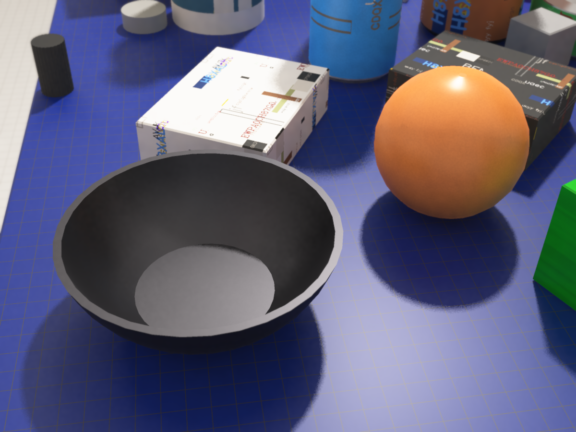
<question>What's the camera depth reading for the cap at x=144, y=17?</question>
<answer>471 millimetres</answer>
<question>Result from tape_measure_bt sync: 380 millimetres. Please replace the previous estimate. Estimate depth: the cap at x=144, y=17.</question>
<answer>380 millimetres</answer>
